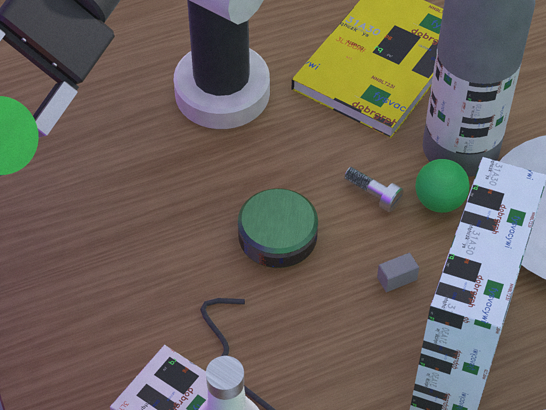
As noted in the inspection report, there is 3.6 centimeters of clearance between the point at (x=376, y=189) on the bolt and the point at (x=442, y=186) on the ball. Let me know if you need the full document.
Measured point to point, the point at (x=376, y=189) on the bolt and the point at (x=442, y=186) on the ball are 3.6 centimeters apart.
